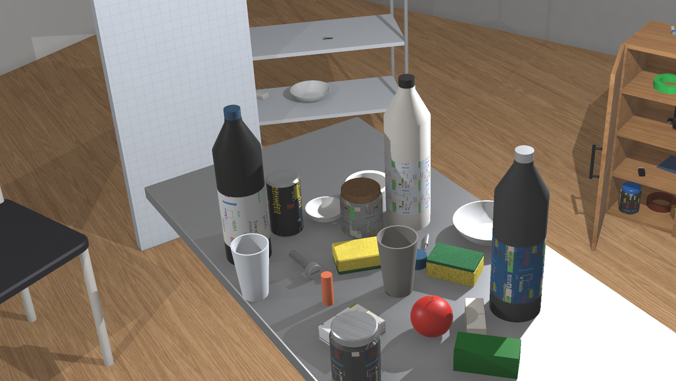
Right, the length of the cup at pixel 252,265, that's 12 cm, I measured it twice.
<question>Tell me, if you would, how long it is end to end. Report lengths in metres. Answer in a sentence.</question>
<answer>I'll go with the given 0.12 meters.</answer>
